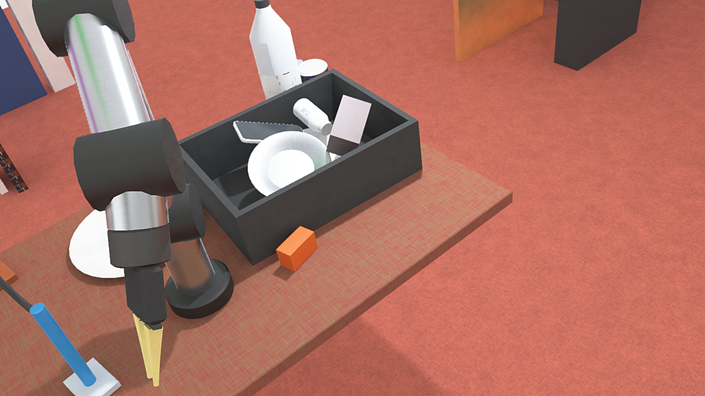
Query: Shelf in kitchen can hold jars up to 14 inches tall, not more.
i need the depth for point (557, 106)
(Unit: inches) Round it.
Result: 110
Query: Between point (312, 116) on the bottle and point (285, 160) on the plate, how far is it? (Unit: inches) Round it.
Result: 5
